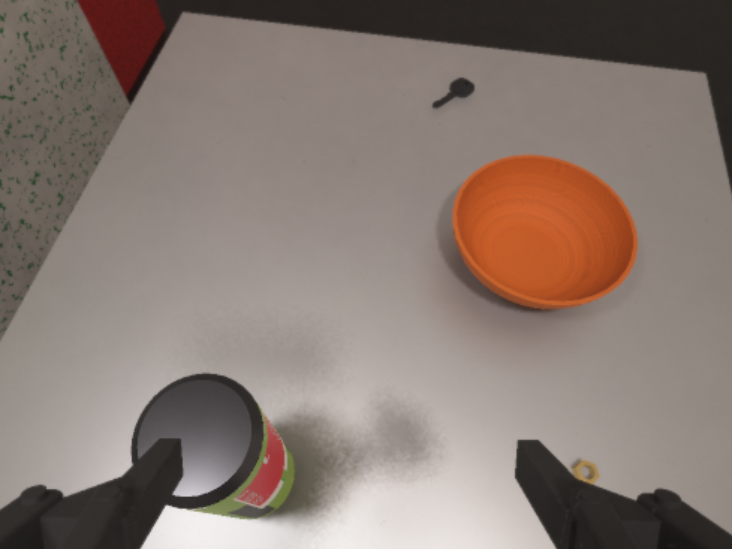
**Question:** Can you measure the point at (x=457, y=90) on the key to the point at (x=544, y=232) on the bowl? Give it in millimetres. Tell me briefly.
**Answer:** Roughly 172 mm.

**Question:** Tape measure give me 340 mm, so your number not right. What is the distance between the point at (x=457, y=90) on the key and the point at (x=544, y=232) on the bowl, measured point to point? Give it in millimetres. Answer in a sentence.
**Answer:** You said it's 340 mm.

